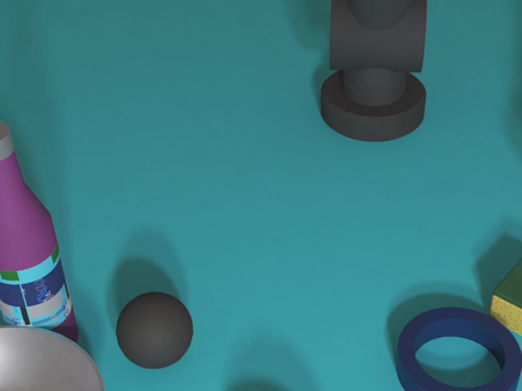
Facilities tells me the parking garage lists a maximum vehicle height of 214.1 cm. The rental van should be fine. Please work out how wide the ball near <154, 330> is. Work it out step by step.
Distance from the camera ~ 76.1 cm
Opposite edges: (127, 357), (181, 303)
Size in the image = sqrt((181 - 127)**2 + (357 - 303)**2) = 76 px
Focal length ~ 890 px
True size = distance from the camera * size in the image / focal length = 76.1 * 76 / 890 = 6.5 cm
